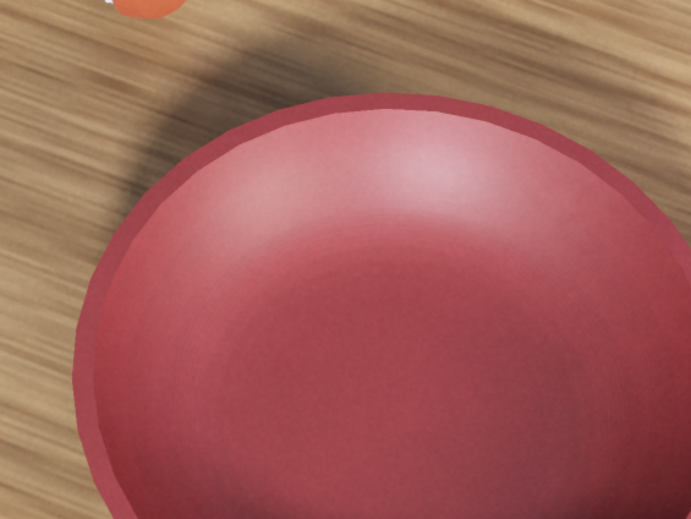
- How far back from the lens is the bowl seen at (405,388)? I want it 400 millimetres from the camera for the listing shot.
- 370 millimetres
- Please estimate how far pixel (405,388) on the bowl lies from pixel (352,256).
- 24 millimetres
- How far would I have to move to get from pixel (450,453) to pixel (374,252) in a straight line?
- 35 millimetres
